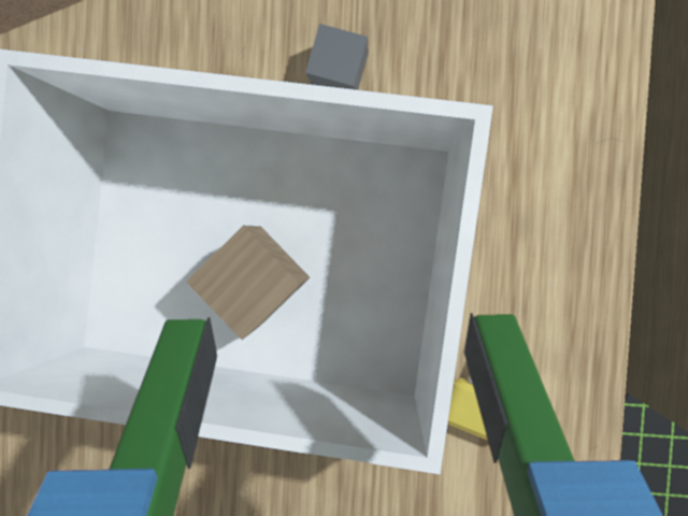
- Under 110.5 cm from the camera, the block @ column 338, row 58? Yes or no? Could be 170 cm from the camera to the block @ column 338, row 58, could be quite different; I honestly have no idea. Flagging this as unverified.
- Yes
